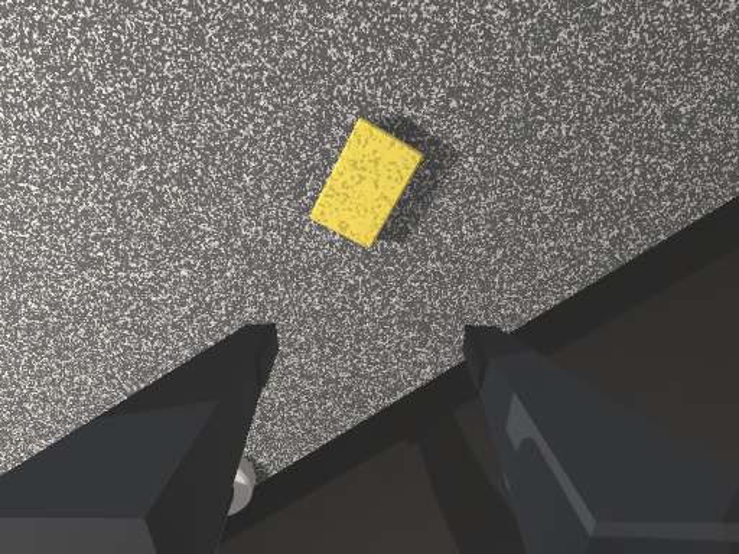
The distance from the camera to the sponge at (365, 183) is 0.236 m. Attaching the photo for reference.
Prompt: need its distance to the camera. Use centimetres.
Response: 23.6 cm

